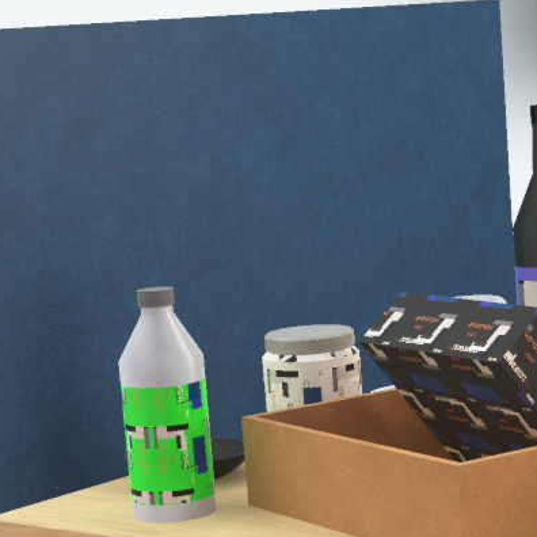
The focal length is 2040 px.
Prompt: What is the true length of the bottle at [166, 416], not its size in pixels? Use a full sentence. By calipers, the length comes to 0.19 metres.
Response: Along its longest axis, the bottle at [166, 416] measures 0.19 metres.

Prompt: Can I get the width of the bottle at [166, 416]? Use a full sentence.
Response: The width across the bottle at [166, 416] works out to 0.07 metres.

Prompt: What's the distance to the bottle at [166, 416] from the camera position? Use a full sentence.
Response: The camera is separated from the bottle at [166, 416] by 1.65 metres.

